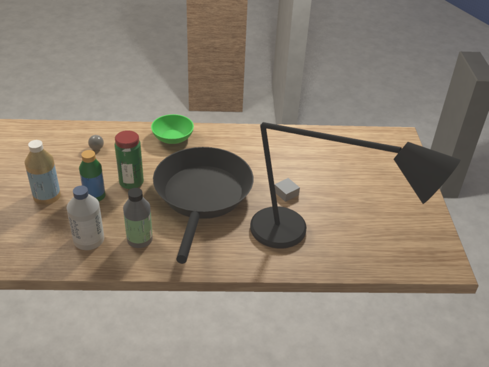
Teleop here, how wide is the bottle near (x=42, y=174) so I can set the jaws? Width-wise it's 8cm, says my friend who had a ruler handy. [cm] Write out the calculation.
True size = 8.0 cm (from the question)
Answer: 8.0 cm
